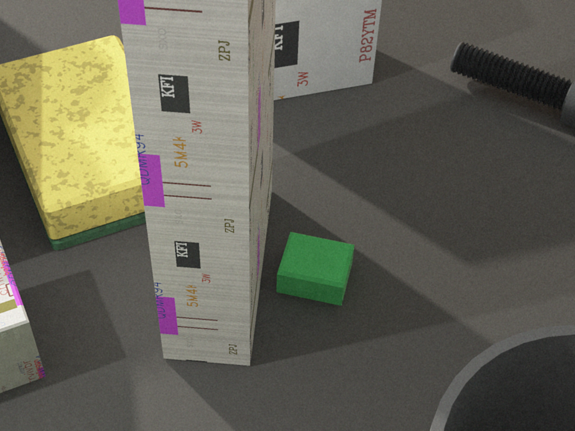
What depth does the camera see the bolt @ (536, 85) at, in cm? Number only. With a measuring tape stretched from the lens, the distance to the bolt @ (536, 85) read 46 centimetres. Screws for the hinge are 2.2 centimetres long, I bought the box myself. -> 46
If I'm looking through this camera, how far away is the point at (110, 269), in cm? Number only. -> 40.2
